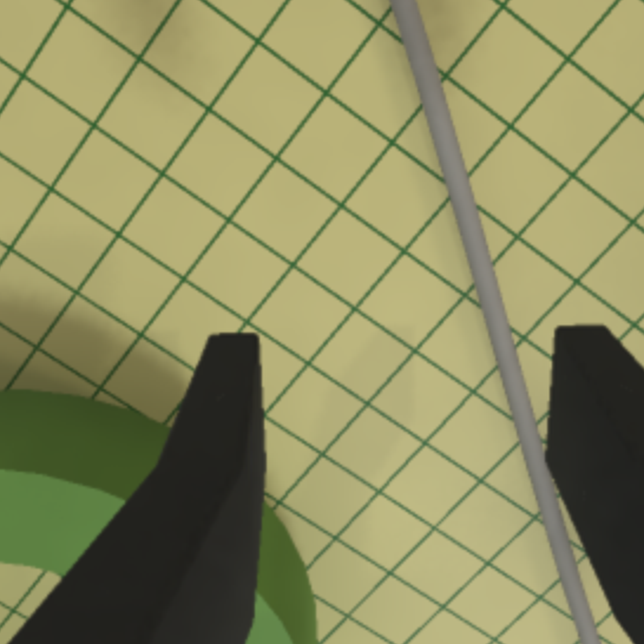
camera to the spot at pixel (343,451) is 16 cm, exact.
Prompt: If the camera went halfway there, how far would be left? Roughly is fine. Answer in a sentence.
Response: That would be 8 cm.

